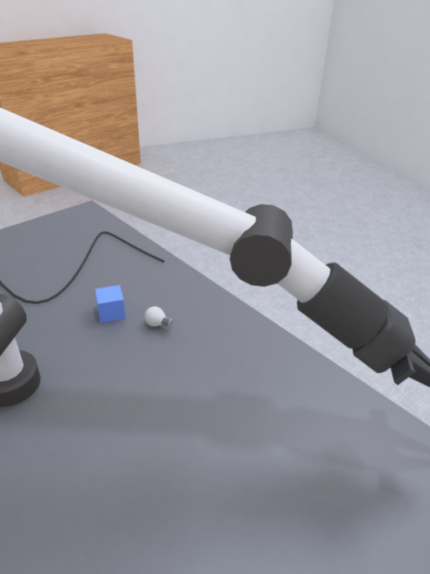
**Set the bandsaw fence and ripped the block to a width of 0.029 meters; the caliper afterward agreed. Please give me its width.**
0.029 meters

